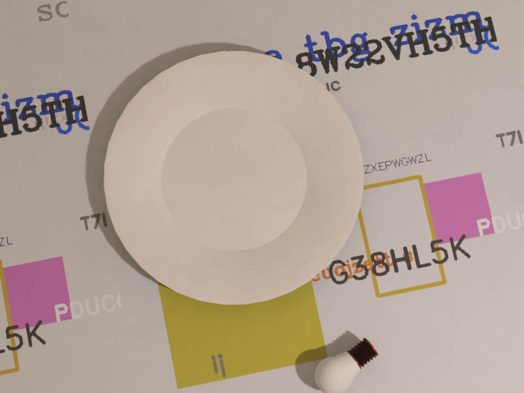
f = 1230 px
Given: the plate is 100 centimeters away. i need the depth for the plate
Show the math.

Depth ≈ 100.0 cm, as given
No estimate is needed, so the answer is 100.0 cm.
